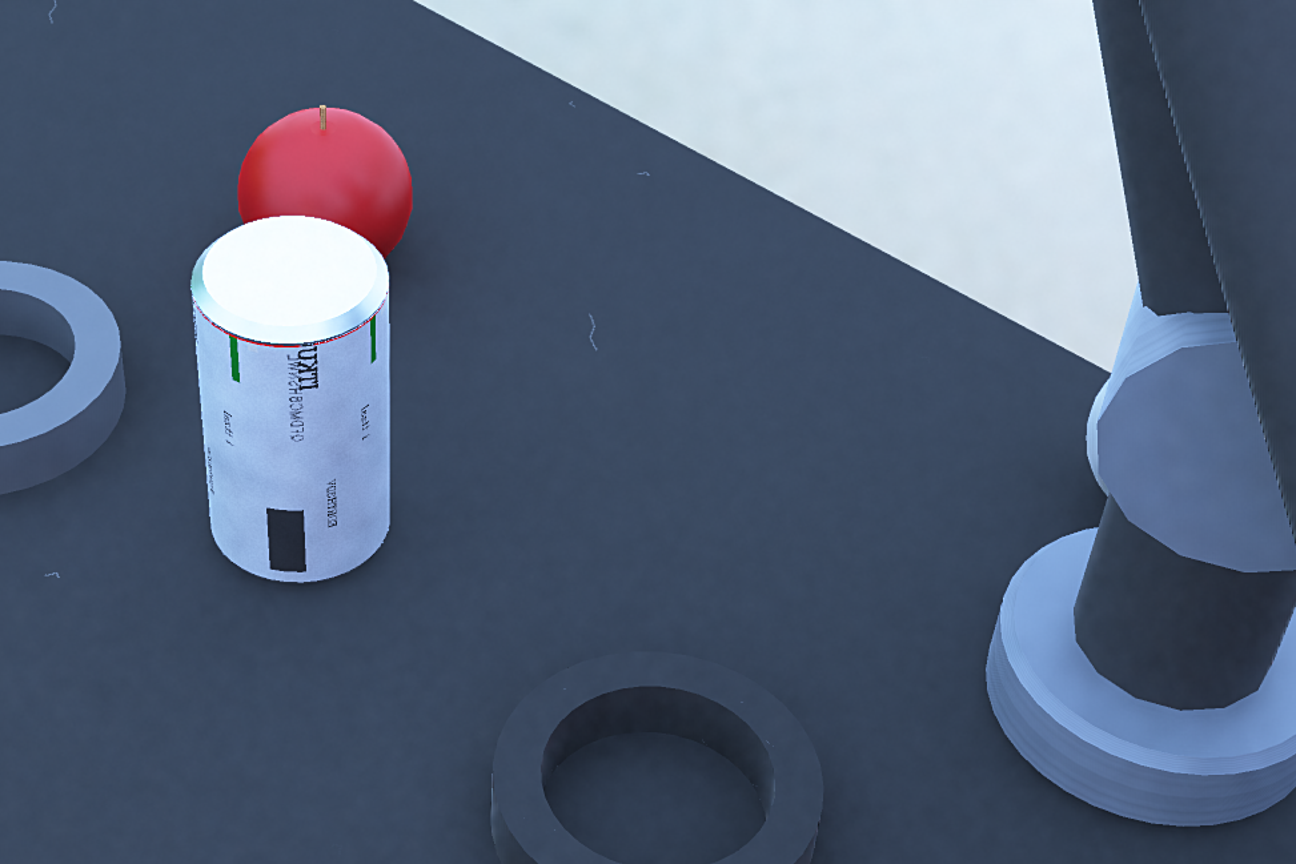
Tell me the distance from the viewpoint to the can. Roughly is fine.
77 cm

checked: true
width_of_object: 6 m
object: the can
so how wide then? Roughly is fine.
Roughly 6 cm. The 6 m figure must have the wrong number or unit.

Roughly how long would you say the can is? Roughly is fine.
13 cm

